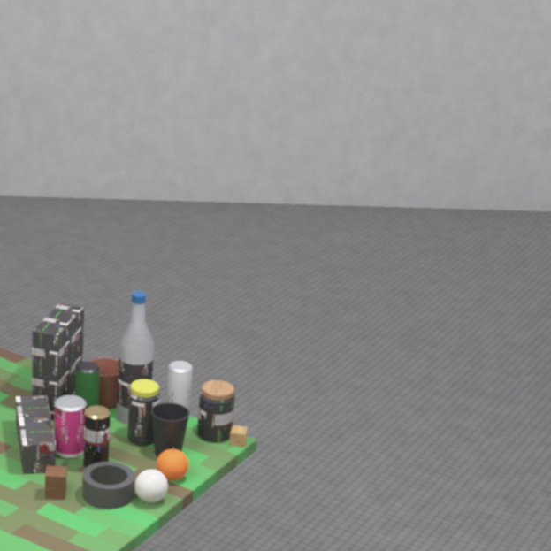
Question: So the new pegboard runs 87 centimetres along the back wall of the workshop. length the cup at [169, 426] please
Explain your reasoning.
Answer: Distance from the camera ~ 288.2 cm
Edge pixels: (169, 402), (173, 449)
Size in pixels = sqrt((173 - 169)**2 + (449 - 402)**2) = 47 px
Focal length ~ 1350 px
Actual size = distance from the camera * size in pixels / focal length = 288.2 * 47 / 1350 = 10.0 cm
